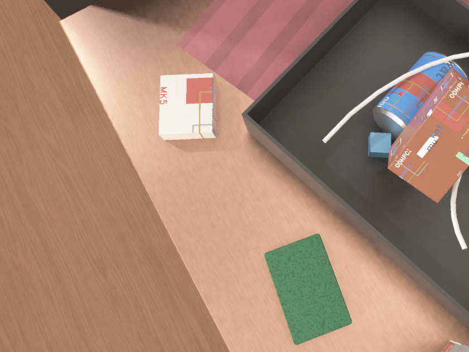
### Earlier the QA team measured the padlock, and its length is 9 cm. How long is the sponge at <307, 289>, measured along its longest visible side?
About 11 cm, I think.

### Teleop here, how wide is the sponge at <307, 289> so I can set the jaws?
Around 7.2 cm, I'd say.

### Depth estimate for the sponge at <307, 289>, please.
It's about 66 cm away.

